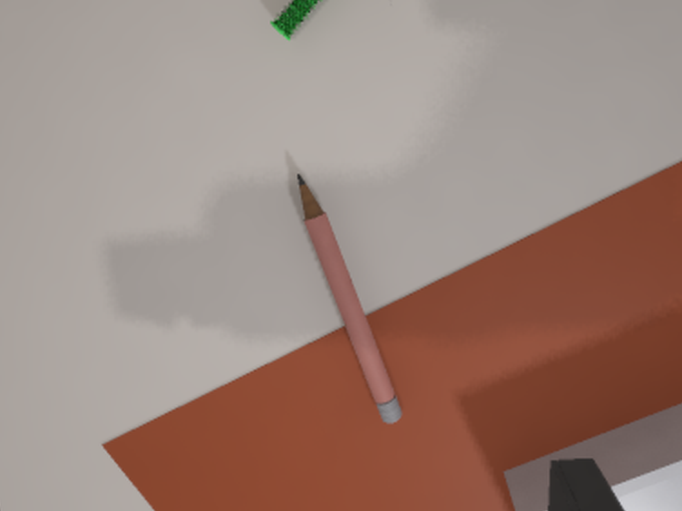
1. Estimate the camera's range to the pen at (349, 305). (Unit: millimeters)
213
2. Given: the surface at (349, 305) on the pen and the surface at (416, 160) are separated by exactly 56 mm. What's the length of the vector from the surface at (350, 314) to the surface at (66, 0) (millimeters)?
135
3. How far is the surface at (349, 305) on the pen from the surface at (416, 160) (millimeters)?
56
